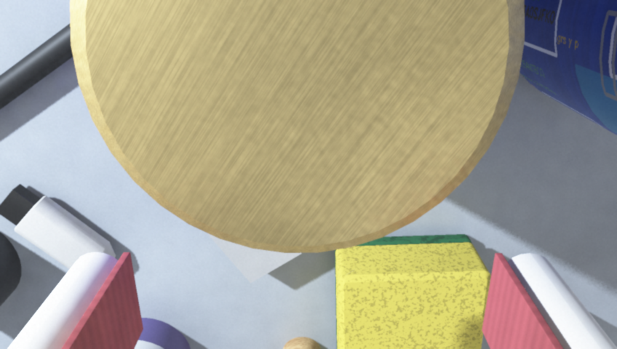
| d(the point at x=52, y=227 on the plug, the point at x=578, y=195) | 22 centimeters |
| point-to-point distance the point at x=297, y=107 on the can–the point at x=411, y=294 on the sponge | 13.2 centimeters |
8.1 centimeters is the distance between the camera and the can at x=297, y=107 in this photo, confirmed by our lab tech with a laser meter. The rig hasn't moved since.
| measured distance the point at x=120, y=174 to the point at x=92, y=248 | 3.4 centimeters |
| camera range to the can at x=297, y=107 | 8.1 centimeters |
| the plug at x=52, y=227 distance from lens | 20.5 centimeters |
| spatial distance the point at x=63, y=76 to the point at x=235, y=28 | 14.1 centimeters |
